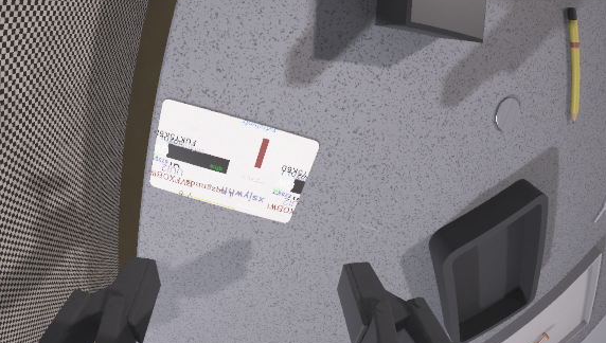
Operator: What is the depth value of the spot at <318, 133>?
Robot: ~16.1 cm
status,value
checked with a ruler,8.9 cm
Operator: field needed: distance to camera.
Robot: 8.9 cm
